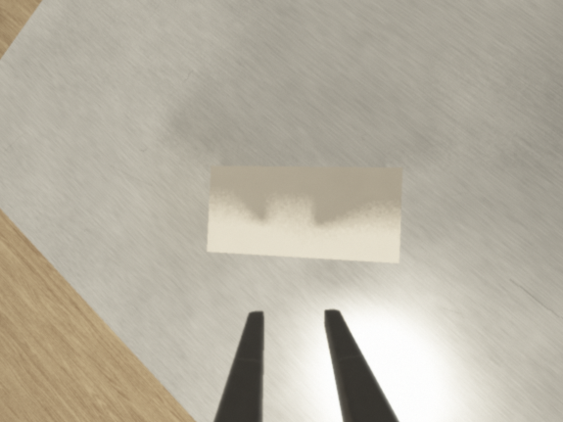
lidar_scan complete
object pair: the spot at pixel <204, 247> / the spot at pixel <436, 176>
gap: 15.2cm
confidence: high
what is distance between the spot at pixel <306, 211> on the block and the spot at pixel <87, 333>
109.6cm
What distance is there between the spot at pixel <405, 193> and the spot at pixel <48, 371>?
123.7cm
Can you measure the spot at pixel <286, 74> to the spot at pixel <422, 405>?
I get 21.9cm.
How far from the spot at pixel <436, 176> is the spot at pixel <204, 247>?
15.2cm
